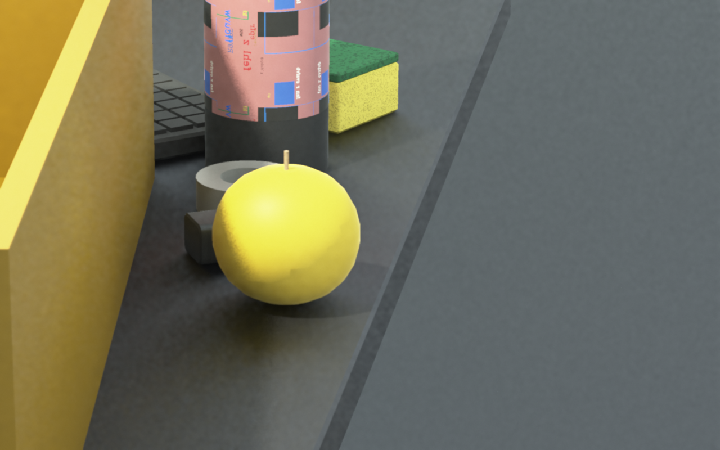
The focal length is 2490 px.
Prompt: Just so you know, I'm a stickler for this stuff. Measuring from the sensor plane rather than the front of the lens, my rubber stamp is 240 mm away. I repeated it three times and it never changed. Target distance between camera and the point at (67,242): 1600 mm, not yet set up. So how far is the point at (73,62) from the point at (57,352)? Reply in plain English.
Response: The direct distance between the point at (73,62) and the point at (57,352) works out to 155 mm.

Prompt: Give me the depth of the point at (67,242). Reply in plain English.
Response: The distance between the lens and the point at (67,242) is 1071 mm.

